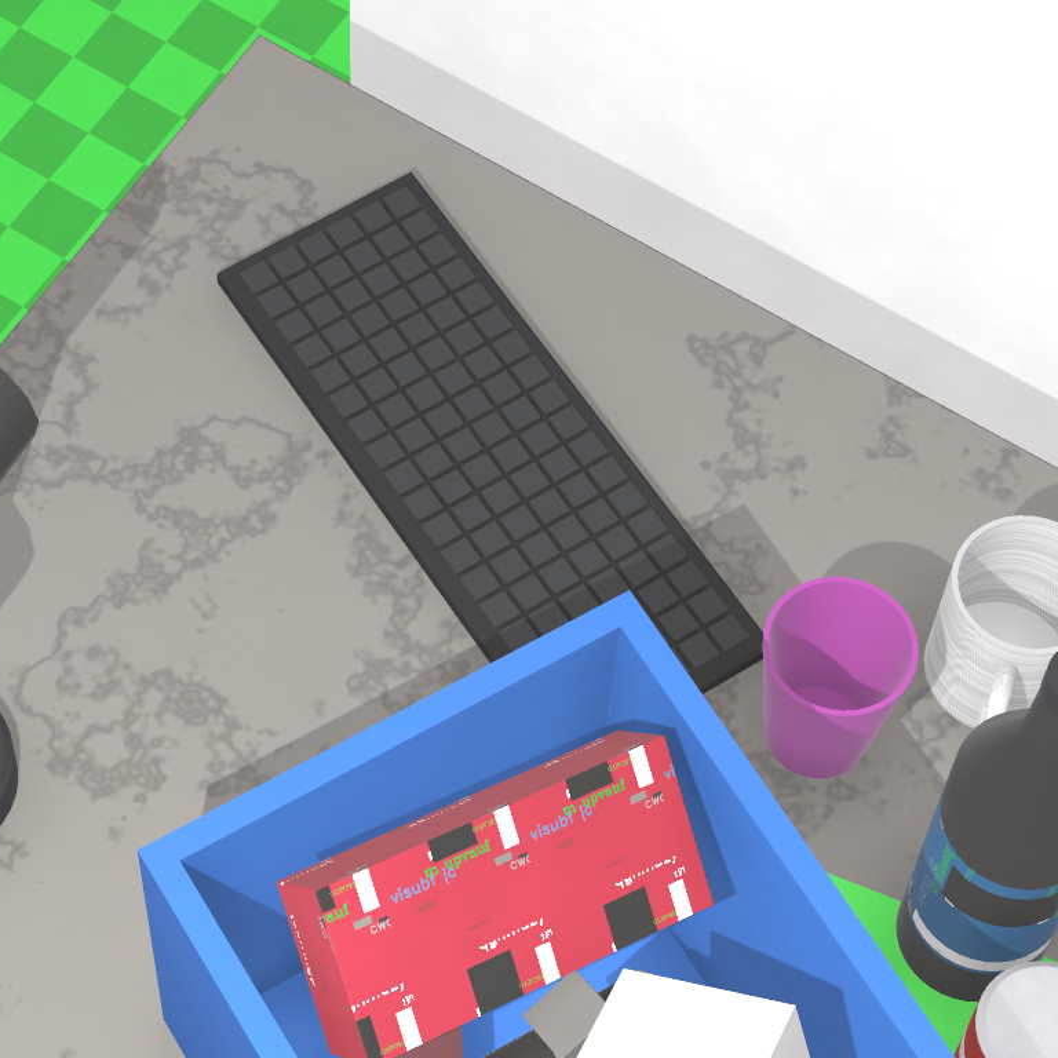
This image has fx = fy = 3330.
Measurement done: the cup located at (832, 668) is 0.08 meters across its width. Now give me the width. 0.08 meters
